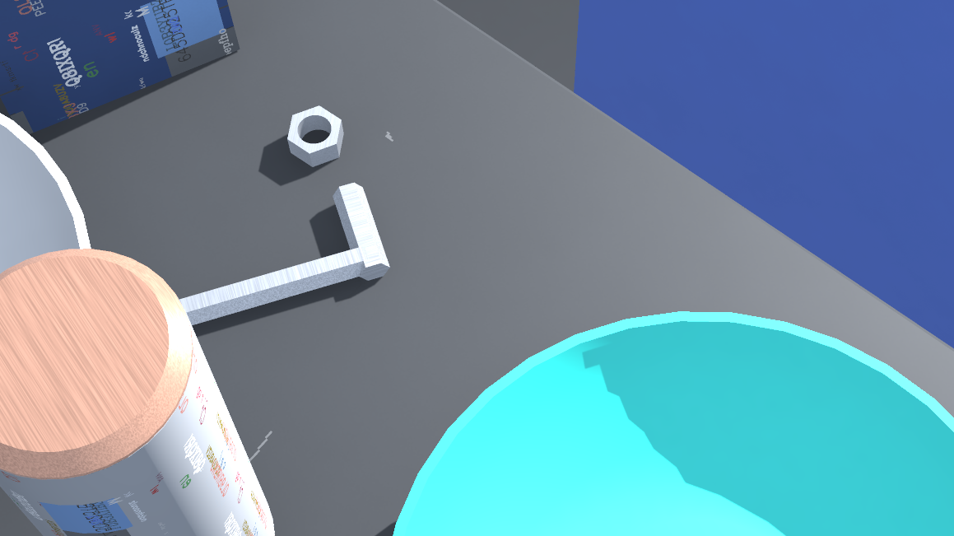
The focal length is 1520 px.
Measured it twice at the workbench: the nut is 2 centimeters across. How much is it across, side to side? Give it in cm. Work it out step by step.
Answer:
True size = 2.0 cm (as stated)
Answer: 2.0 cm
